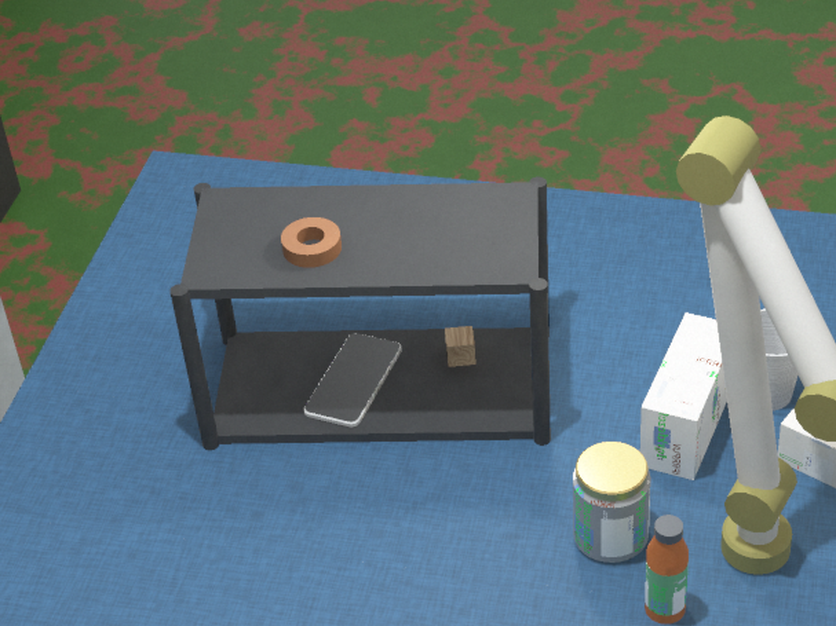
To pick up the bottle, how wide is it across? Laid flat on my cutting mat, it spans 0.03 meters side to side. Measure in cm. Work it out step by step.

Actual span = 3.0 cm (as stated)
There's nothing to calculate: the width is 3.0 cm.
